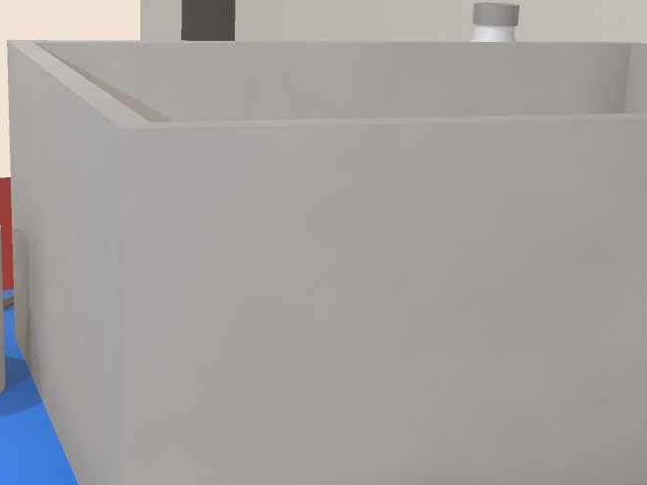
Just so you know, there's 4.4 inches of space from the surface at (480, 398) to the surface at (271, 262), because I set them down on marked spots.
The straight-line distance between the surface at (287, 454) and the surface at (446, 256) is 3.9 inches.
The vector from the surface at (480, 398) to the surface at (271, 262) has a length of 4.4 inches.
